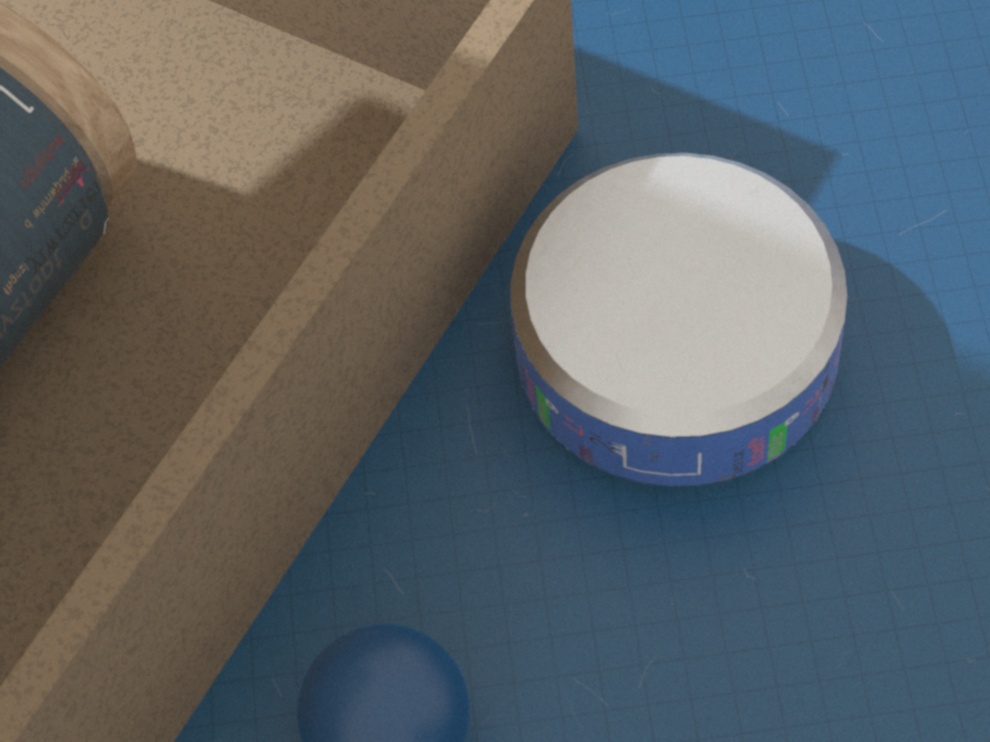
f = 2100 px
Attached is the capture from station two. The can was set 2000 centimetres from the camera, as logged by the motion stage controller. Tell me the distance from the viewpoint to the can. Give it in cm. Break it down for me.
2000 centimetres can't be right, so I'll go by the picture.
True size ≈ 8.3 cm
Edge pixels: (512, 319), (844, 319)
Apparent size = 844 − 512 = 332 px
Depth = focal length × true size / apparent size = 2100 × 8.3 / 332 = 52.5 cm
